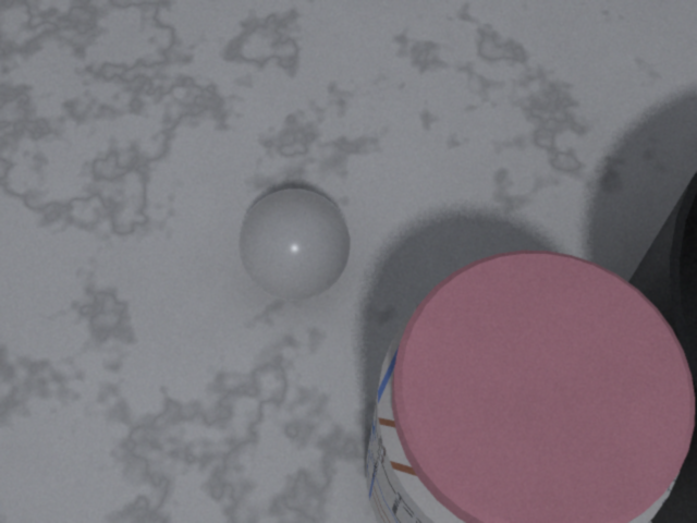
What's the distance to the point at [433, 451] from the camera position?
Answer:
Maybe 26.4 cm.
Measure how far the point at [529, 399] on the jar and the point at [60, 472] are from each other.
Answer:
Roughly 18.8 cm in a straight line.
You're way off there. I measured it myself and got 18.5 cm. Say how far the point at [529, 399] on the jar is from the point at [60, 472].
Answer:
Straight line: 18.5 cm.
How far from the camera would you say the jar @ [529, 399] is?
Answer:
Depth: 26.6 cm.
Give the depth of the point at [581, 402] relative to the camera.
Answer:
26.6 cm from the camera.
